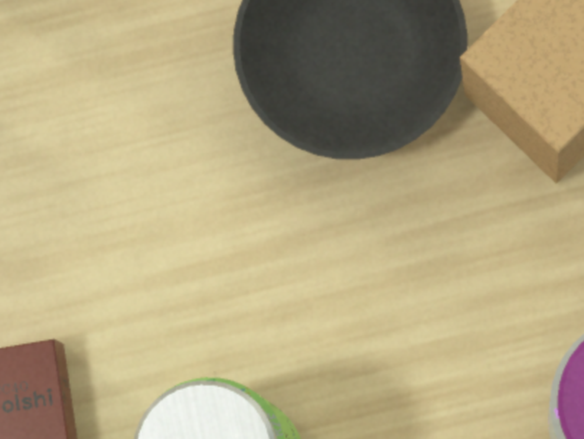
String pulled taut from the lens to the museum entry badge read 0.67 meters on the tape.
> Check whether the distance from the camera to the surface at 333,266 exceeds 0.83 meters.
yes
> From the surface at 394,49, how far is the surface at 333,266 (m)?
0.1 meters
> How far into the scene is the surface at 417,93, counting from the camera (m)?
1.26 meters
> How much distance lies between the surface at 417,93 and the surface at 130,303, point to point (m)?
0.15 meters
